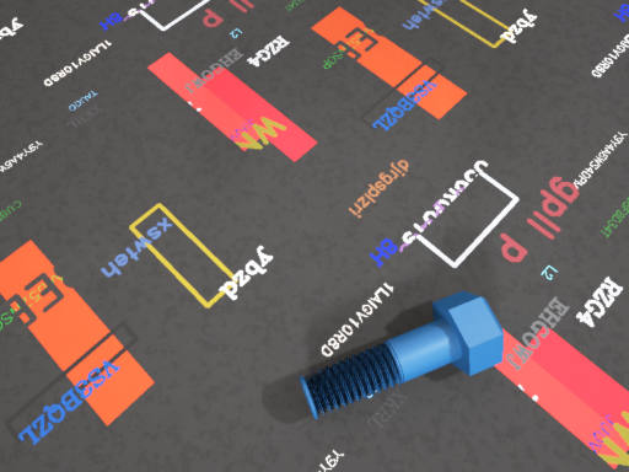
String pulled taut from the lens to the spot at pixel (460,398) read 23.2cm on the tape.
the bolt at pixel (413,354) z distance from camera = 21.6cm
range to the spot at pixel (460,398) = 23.2cm
